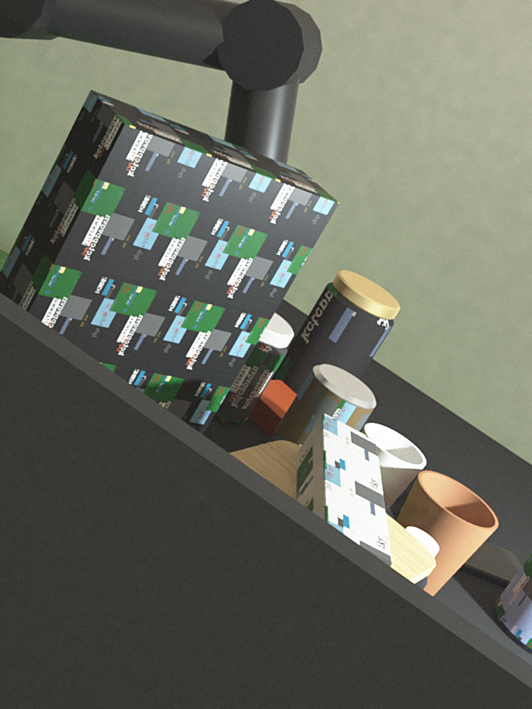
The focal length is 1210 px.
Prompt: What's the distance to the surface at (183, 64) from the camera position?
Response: ~363.3 centimetres

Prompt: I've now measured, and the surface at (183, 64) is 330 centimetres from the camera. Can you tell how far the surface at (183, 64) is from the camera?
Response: 330 centimetres

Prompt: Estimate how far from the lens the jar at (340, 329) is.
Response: ~116.6 centimetres

